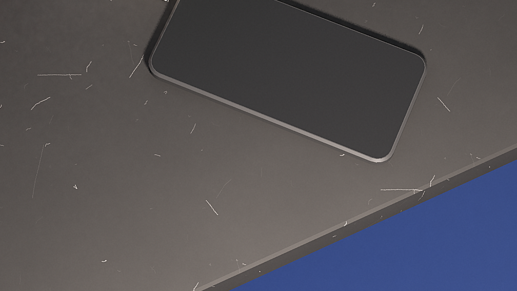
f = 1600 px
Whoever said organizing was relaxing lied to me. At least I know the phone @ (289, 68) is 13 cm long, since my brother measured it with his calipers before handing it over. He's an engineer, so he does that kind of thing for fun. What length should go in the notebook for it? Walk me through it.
Physical span = 13.0 cm (your figure)
So the length is 13.0 cm.
